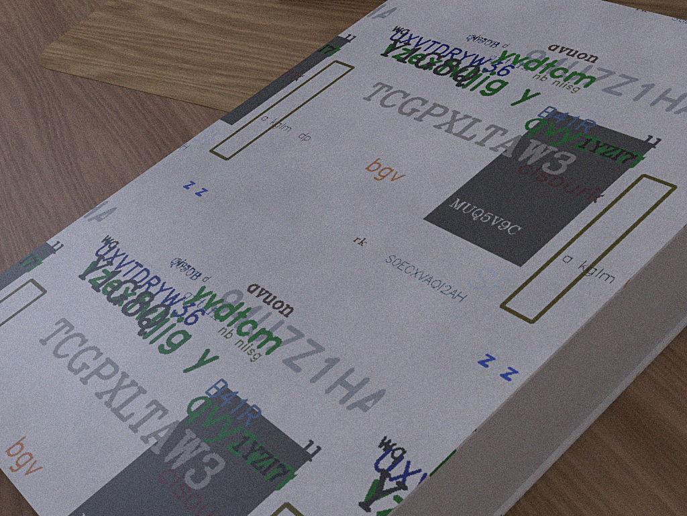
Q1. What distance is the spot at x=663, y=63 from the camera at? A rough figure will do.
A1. 0.29 m

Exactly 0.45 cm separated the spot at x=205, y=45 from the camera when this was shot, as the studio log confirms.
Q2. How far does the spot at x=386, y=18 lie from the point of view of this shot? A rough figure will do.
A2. 0.35 m

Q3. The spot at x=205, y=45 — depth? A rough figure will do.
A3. It looks closer to 0.45 m, so I'd double-check that 0.45 cm.

